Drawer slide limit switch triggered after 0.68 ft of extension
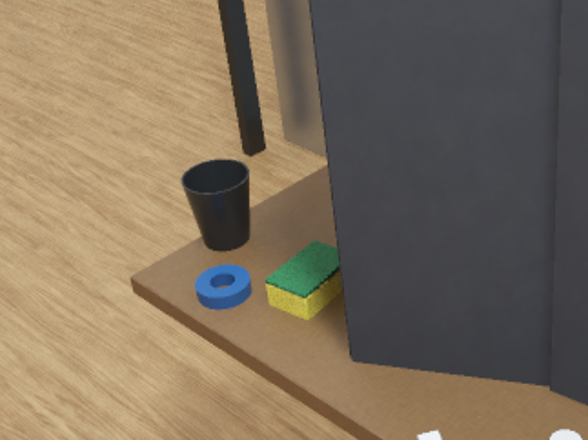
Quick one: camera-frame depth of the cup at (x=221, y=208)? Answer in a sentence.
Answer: The camera is separated from the cup at (x=221, y=208) by 4 ft.
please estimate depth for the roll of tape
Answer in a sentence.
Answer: The z-distance from the camera to the roll of tape is 4 ft.
